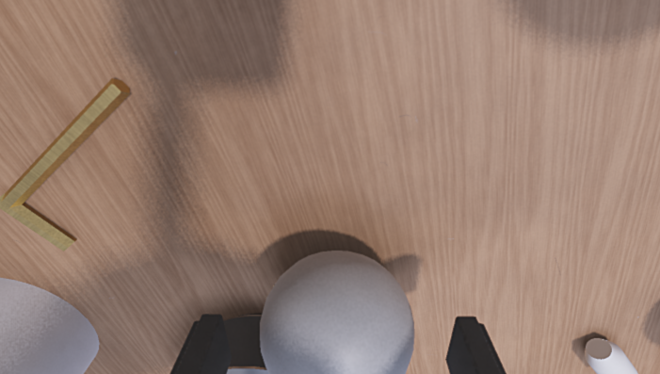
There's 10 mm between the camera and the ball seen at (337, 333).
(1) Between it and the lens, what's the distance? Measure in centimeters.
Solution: I think there's been a mix-up: it looks like 10 centimeters, not 10 mm.
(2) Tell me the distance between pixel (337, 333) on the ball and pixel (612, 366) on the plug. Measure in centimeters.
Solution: 14.6 centimeters.
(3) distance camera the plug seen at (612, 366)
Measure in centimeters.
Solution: 15.4 centimeters.
